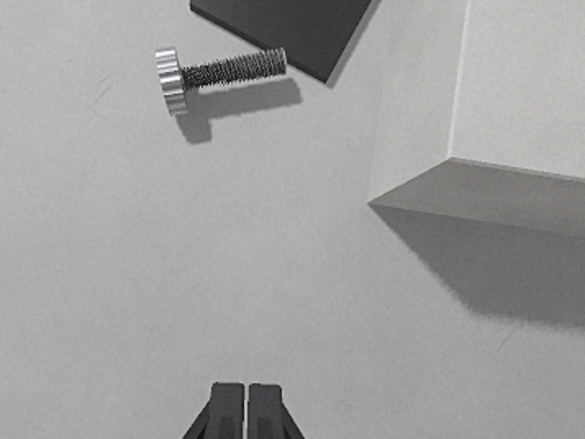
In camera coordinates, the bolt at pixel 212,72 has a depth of 15.9cm.
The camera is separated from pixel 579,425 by 17.7cm.
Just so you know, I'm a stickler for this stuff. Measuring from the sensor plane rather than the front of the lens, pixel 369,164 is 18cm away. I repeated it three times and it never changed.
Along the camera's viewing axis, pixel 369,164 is 18cm out.
